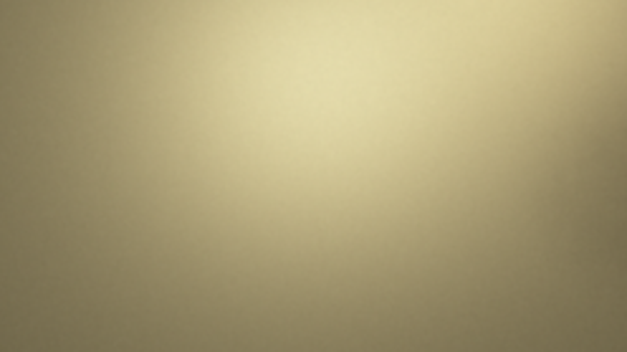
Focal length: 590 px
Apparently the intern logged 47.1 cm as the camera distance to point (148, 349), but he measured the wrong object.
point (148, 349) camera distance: 27.8 cm
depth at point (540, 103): 19.5 cm
